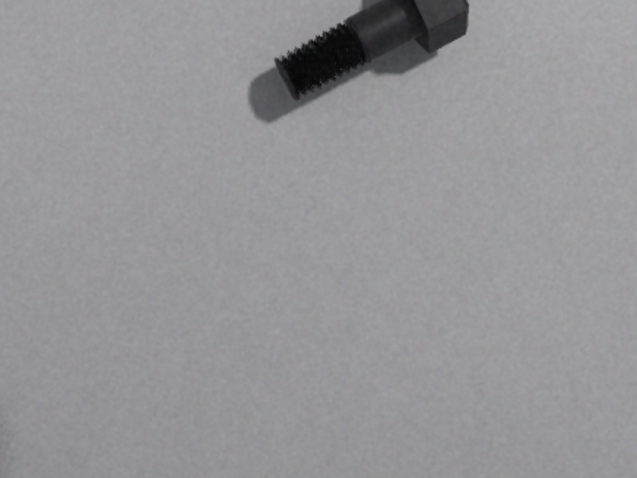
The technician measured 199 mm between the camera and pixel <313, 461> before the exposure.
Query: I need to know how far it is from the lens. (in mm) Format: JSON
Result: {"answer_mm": 199}
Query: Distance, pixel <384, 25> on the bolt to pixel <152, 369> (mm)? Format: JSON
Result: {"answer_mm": 94}
